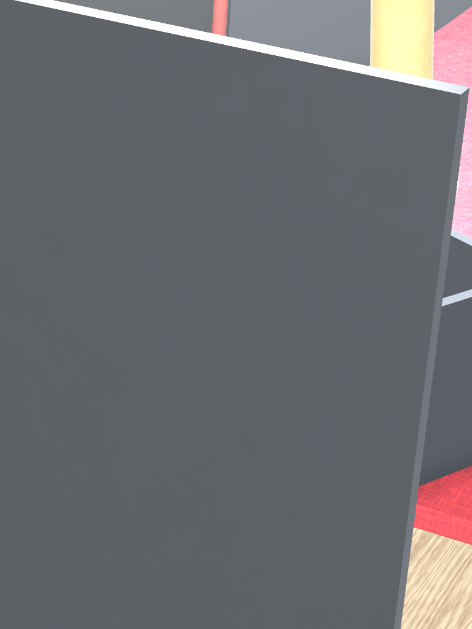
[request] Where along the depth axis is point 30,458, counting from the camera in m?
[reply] 1.71
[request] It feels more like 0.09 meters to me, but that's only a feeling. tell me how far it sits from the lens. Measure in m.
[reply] 1.71
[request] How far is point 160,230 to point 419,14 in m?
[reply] 0.95
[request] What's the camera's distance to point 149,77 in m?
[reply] 1.5
